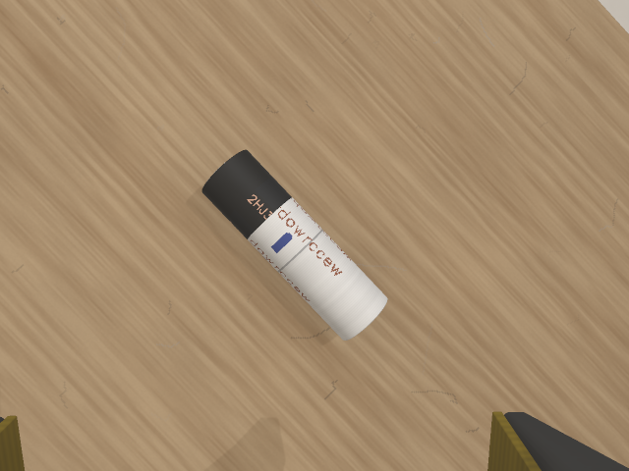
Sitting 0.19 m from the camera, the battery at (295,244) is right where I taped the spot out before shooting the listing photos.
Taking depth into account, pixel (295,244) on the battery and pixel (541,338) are 0.12 m apart.
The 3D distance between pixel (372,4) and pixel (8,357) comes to 0.22 m.
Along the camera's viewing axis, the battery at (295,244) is 0.19 m out.
